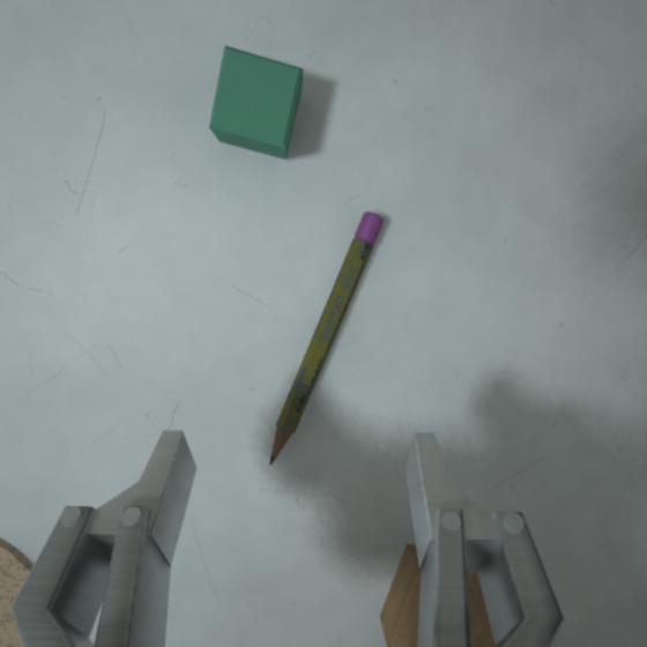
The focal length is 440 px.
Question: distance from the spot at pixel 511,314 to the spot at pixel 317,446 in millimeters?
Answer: Straight line: 111 millimeters.

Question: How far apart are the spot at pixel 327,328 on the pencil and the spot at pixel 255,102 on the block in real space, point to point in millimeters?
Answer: My estimate is 93 millimeters.

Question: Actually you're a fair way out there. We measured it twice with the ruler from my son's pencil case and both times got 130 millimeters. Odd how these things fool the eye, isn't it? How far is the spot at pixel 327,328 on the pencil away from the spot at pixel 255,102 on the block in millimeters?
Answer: It comes to 130 millimeters.

